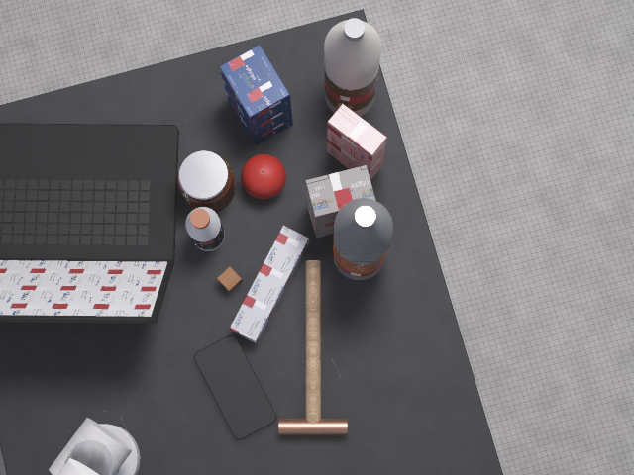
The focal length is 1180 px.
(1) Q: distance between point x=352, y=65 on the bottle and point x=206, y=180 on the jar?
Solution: ~1 foot
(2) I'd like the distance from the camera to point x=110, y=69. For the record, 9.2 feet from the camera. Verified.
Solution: 9.2 feet
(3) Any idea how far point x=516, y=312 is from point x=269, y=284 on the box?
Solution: ~3 feet
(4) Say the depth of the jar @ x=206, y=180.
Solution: ~6.3 feet
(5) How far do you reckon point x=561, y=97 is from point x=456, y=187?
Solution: ~1.1 feet
